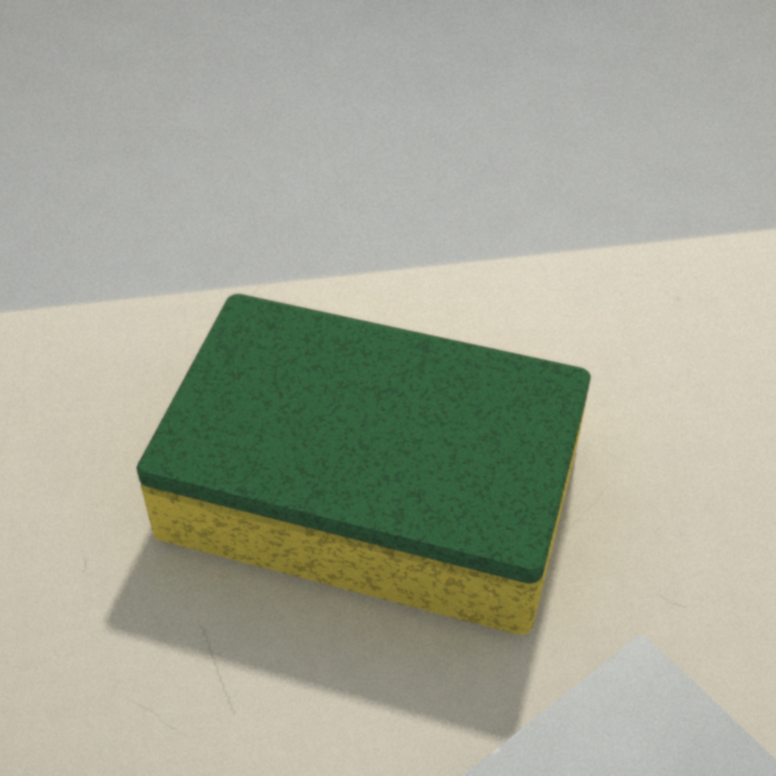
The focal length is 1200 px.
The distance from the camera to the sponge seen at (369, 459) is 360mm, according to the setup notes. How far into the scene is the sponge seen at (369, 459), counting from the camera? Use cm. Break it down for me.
Distance from the camera = 36.0 cm (from the question)
There's nothing to calculate: the depth is 36.0 cm.
